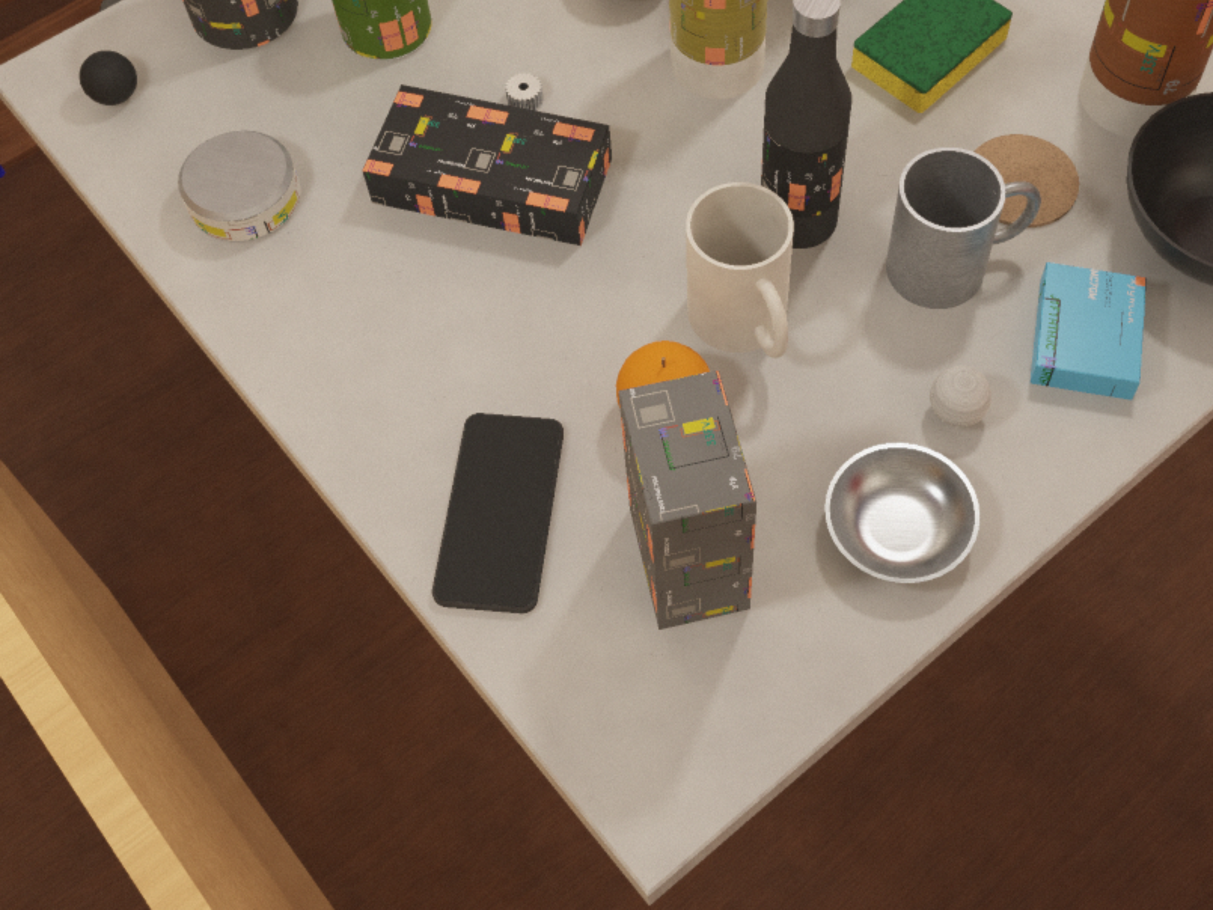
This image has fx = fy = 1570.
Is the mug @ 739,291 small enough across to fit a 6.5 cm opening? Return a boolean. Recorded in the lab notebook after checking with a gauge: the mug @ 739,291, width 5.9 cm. True.
